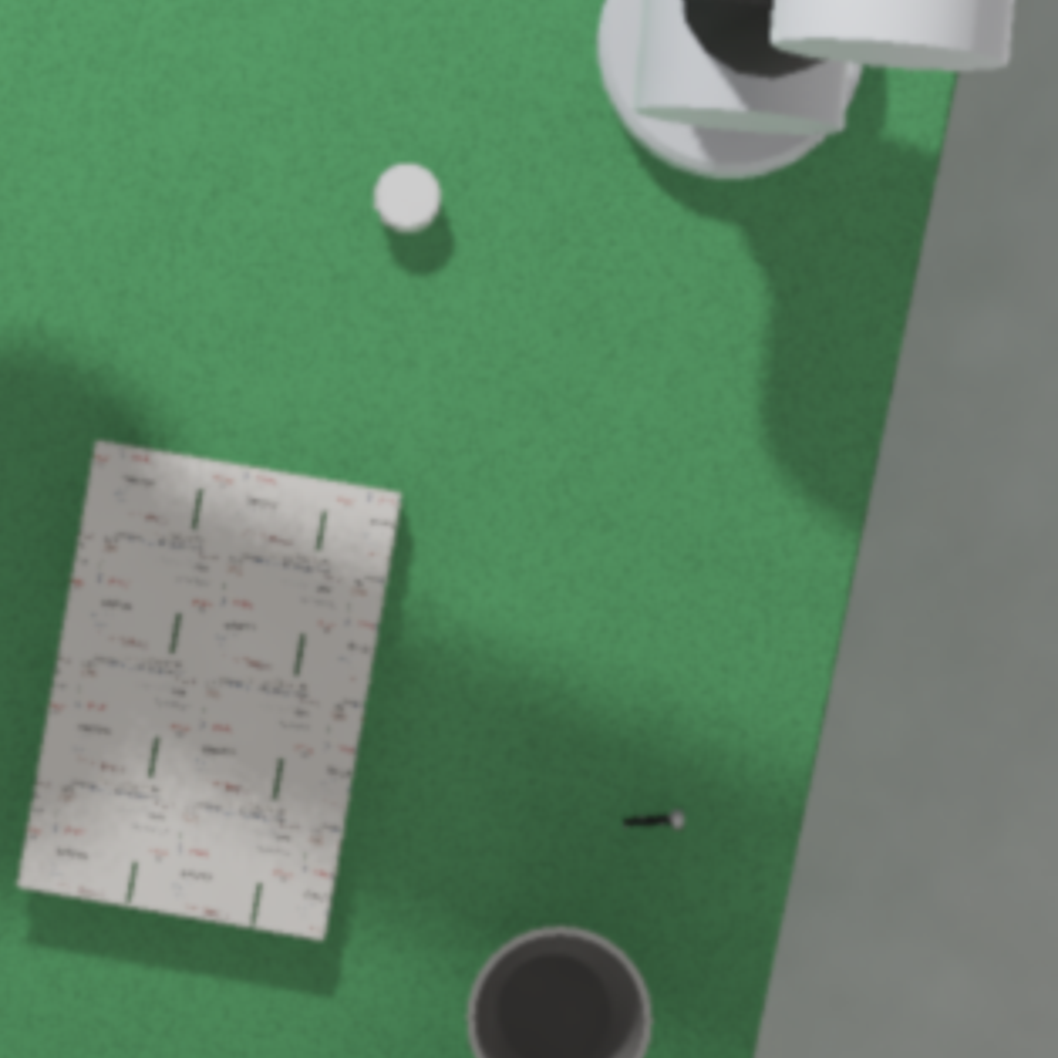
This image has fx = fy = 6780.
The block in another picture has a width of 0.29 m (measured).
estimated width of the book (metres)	0.14
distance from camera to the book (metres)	3.13
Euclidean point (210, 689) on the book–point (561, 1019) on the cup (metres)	0.22
